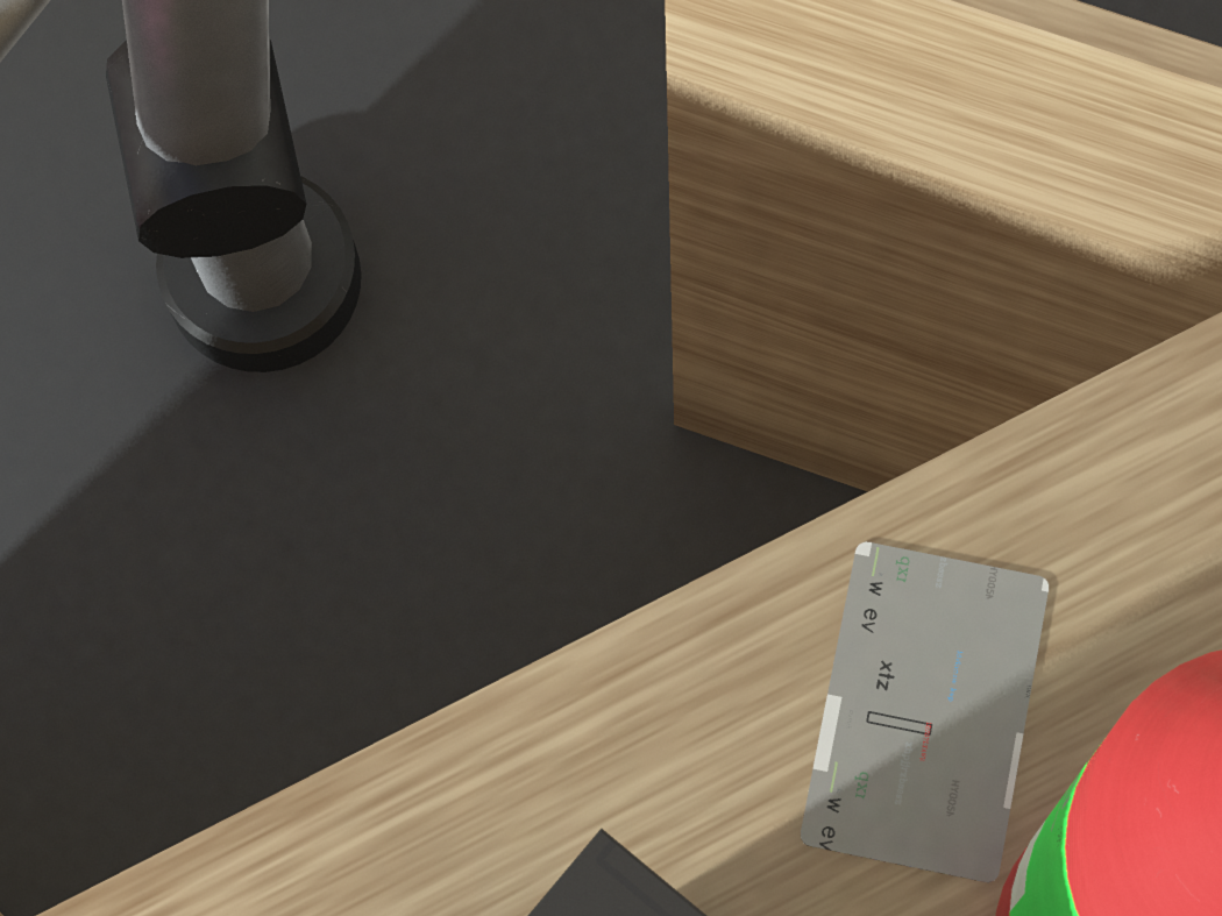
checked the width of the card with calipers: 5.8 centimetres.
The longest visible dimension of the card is 9.2 centimetres.
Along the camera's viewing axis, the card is 82.7 centimetres out.
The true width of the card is 5.8 centimetres.
